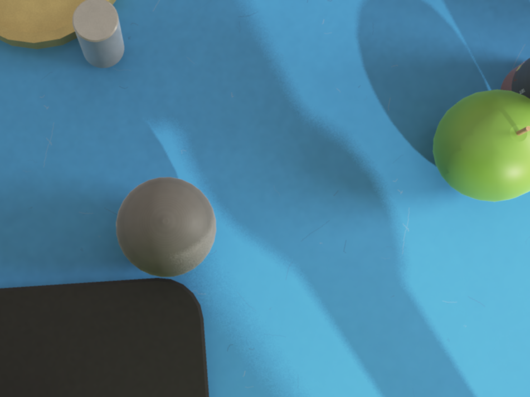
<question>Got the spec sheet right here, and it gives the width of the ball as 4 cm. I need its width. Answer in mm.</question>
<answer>40 millimetres.</answer>
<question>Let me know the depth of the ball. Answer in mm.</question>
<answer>261 millimetres.</answer>
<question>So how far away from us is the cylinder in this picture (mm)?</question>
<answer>282 millimetres.</answer>
